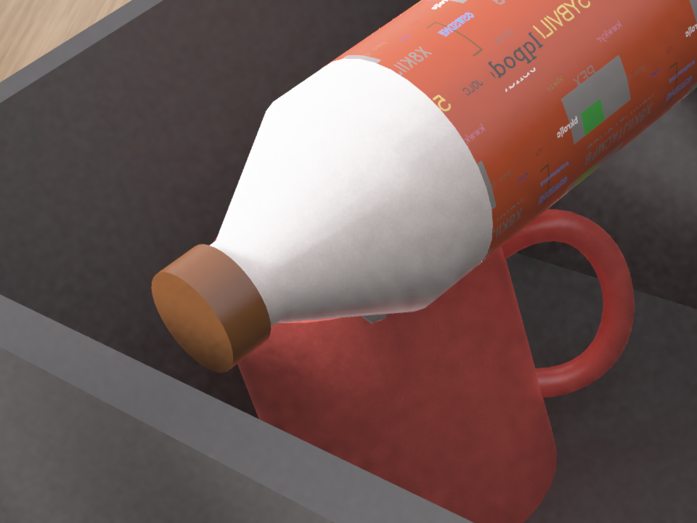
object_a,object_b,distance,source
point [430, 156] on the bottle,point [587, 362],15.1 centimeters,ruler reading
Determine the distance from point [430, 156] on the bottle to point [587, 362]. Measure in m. 0.151 m.
